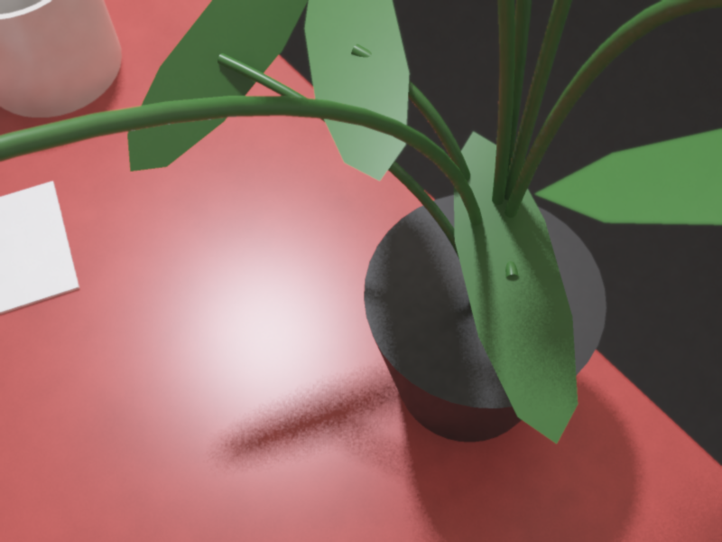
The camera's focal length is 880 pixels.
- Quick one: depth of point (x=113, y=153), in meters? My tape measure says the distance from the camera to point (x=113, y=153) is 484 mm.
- No need to estimate: it's 0.484 metres.
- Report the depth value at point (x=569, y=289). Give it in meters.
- The camera is 0.342 metres from point (x=569, y=289).
